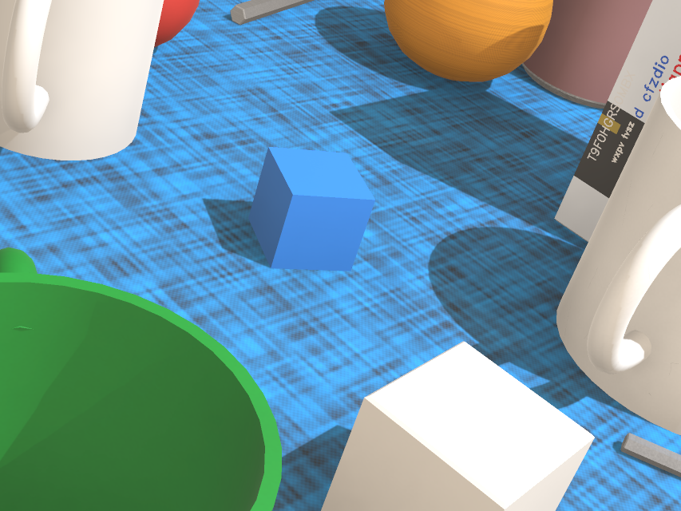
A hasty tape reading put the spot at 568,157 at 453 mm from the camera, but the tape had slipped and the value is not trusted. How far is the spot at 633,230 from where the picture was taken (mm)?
362
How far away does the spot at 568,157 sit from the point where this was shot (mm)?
524
